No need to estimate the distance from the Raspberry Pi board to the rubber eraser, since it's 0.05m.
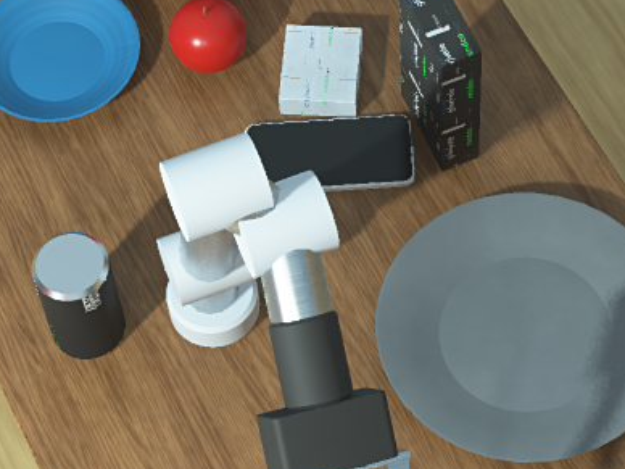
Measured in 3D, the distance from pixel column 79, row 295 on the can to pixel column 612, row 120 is 1.2m.
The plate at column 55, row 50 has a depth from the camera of 2.16m.
